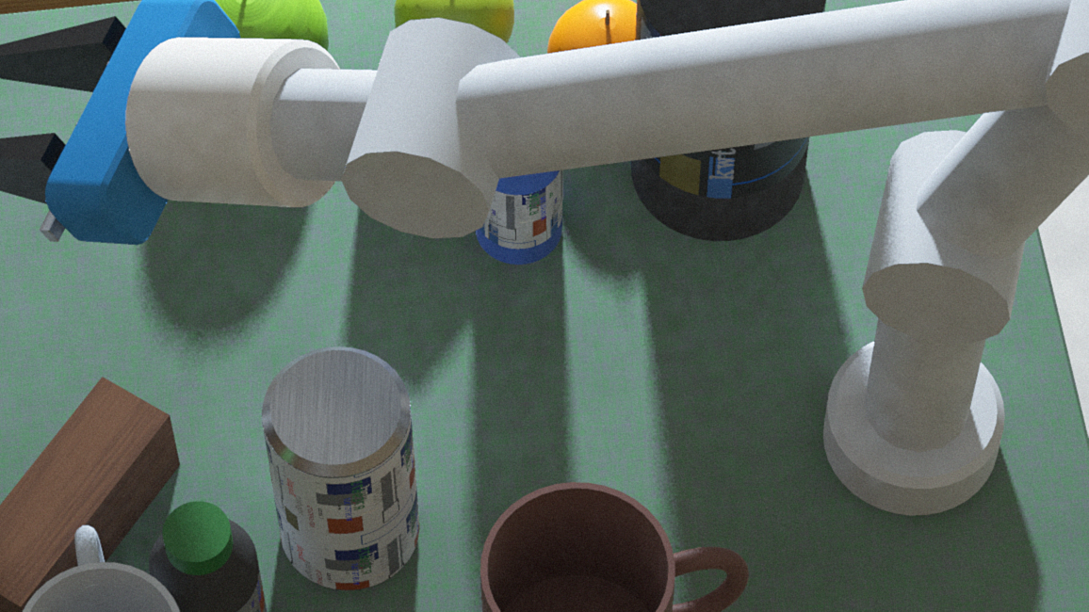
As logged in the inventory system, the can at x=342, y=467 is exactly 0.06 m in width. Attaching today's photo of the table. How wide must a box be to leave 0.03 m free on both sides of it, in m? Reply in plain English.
That would be 0.12 m.
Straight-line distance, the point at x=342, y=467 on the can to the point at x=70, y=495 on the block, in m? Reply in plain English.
Measured point to point, the point at x=342, y=467 on the can and the point at x=70, y=495 on the block are 0.14 m apart.
